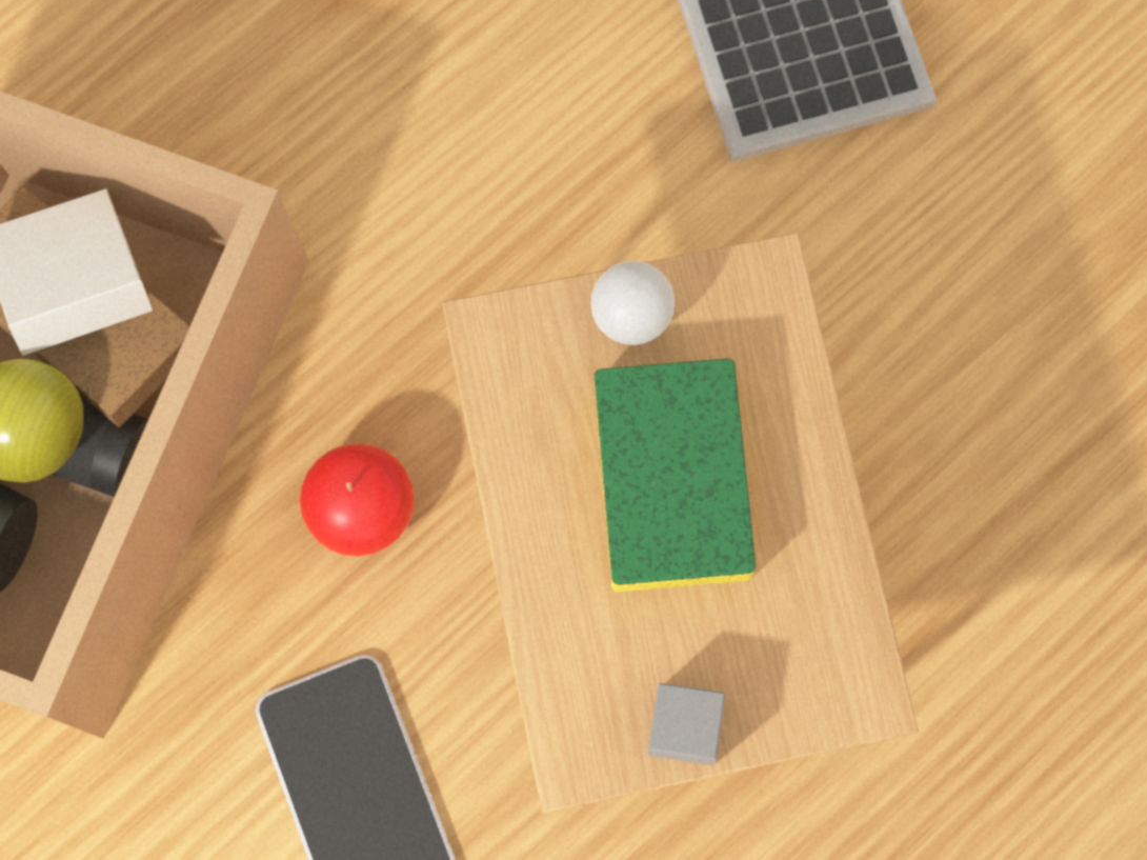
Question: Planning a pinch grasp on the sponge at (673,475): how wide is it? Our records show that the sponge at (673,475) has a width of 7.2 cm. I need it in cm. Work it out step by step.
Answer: Actual size ≈ 7.2 cm (your figure)
Answer: 7.2 cm
